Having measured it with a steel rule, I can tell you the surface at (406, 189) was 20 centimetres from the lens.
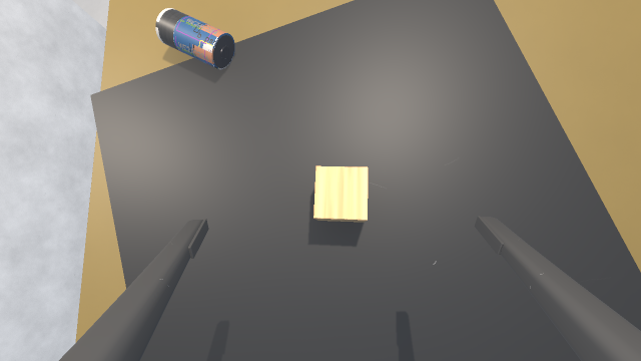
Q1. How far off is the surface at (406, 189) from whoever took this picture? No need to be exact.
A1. 20 centimetres

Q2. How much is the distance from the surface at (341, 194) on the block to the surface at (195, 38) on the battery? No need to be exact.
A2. 15 centimetres

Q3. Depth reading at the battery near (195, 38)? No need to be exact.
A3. 21 centimetres

